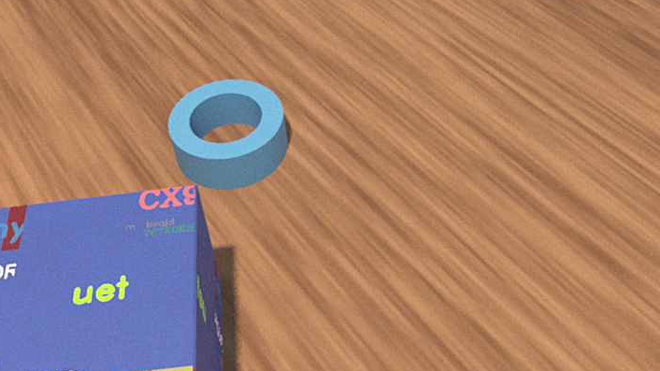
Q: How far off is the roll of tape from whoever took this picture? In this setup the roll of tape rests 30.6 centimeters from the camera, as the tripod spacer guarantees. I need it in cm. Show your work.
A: Distance from the camera ≈ 30.6 cm (given)
So the depth is 30.6 cm.
